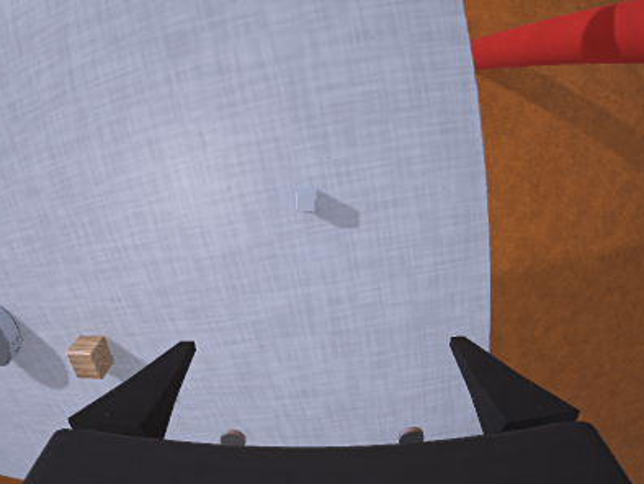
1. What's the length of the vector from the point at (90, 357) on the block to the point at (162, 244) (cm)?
15.8 centimetres
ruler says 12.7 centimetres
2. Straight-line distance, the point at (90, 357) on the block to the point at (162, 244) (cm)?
12.7 centimetres
